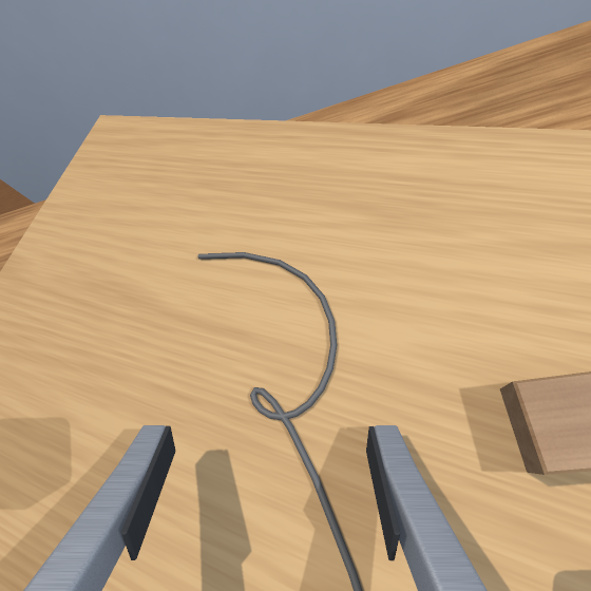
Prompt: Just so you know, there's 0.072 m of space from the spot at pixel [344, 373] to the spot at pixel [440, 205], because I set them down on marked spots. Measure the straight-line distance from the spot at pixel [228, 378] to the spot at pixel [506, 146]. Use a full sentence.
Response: As the crow flies, the spot at pixel [228, 378] to the spot at pixel [506, 146] is 0.136 m.

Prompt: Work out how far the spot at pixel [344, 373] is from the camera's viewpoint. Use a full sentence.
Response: The camera is separated from the spot at pixel [344, 373] by 0.118 m.

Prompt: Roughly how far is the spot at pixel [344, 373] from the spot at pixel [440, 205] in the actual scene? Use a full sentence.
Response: The Euclidean distance from the spot at pixel [344, 373] to the spot at pixel [440, 205] measures 0.072 m.

